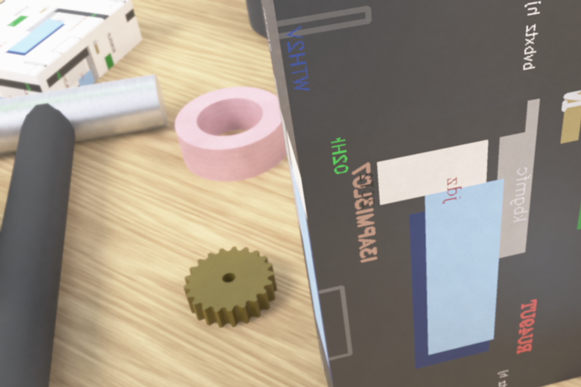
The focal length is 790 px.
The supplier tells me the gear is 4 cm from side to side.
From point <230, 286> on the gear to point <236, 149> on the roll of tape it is 9.1 cm.
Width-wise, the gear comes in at 4 cm.
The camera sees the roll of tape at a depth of 41.7 cm.
